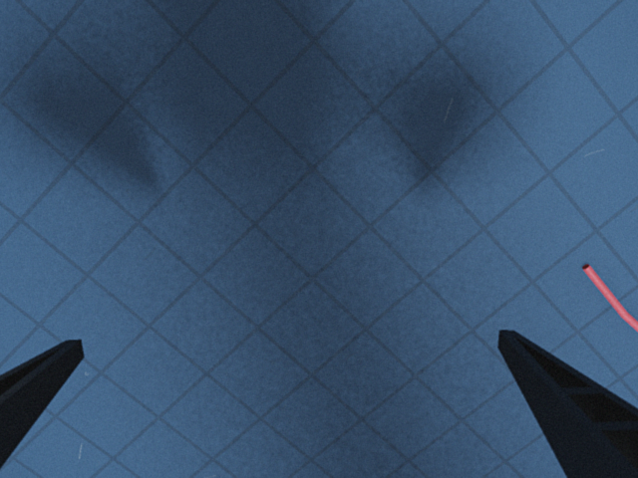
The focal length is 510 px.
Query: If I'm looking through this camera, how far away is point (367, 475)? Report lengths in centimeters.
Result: 22.6cm
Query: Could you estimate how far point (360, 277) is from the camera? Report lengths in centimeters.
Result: 19.7cm
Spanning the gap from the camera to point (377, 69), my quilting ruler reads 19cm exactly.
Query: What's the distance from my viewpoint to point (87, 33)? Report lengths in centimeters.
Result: 18.9cm
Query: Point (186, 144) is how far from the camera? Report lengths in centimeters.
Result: 20.1cm
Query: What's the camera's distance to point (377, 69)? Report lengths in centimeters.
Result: 19cm
